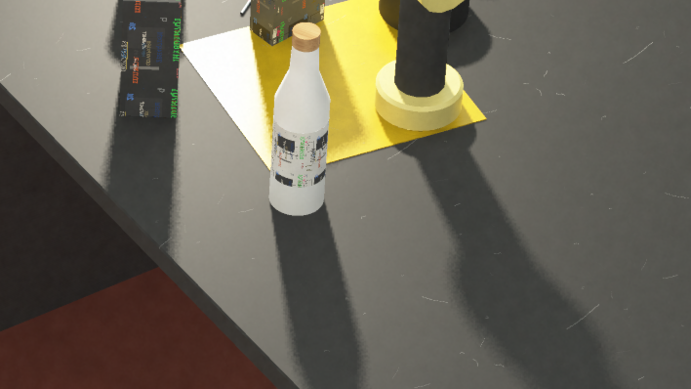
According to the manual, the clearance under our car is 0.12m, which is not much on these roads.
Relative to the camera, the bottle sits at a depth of 4.9m.
